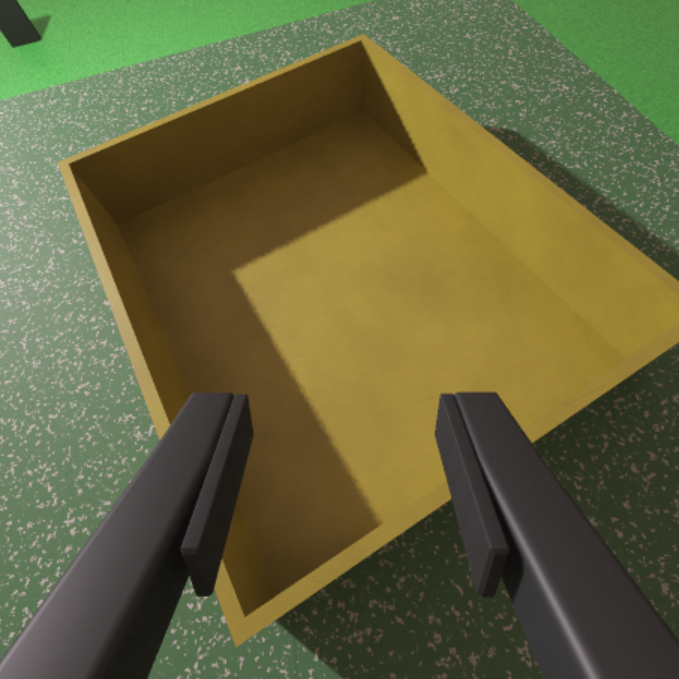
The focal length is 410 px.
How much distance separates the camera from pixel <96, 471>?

About 23.4 centimeters

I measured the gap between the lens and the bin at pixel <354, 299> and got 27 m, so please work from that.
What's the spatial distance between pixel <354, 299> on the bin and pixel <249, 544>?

About 15.1 centimeters

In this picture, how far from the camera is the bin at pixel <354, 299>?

It looks closer to 26.8 centimeters, so I'd double-check that 27 m.

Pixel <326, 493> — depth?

About 21.6 centimeters

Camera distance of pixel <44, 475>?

About 23.6 centimeters

